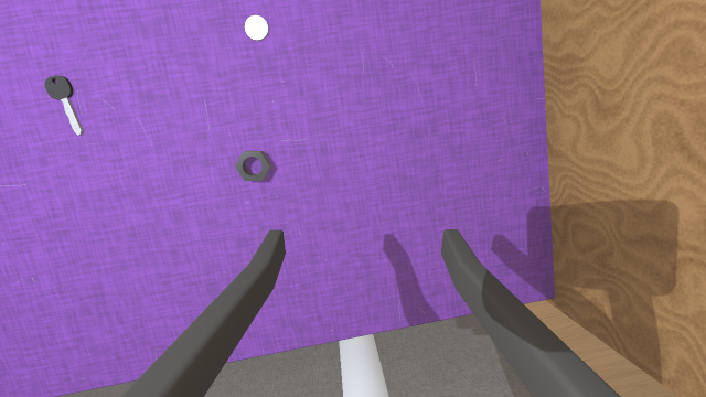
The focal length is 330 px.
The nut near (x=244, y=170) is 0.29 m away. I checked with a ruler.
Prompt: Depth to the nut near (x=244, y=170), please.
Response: 0.29 m

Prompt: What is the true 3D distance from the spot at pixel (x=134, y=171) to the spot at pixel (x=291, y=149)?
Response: 0.139 m

